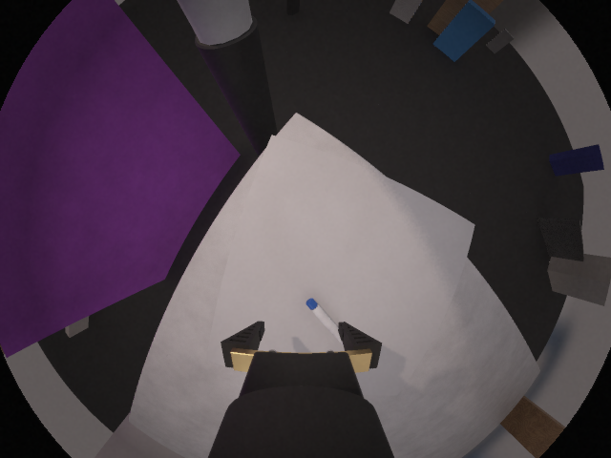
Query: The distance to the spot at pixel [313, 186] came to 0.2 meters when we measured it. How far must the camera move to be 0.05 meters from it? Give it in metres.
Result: Going by the figure you gave, it's 0.15 meters.
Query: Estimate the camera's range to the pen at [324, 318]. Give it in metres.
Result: Depth: 0.196 meters.
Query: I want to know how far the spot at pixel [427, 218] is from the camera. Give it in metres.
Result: 0.208 meters.
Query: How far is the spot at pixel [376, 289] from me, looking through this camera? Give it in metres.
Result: That's 0.208 meters.
